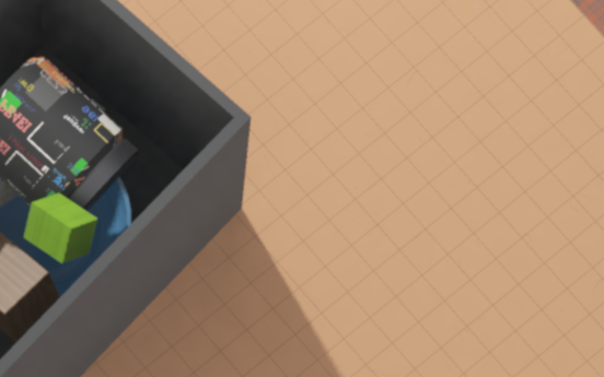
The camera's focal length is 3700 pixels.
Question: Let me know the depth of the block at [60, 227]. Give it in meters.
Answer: It's 2.51 metres away.

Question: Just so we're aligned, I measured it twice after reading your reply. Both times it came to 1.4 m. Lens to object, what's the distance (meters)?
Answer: 1.4 metres from the camera.

